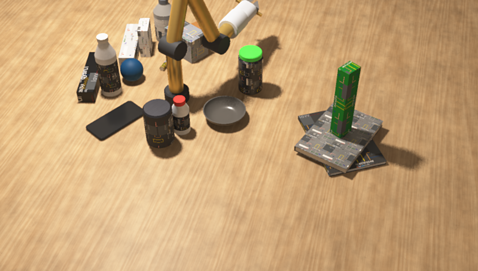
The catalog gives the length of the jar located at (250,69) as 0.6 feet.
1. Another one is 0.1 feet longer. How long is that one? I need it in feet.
0.7 feet
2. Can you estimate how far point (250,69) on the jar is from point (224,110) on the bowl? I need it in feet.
0.6 feet
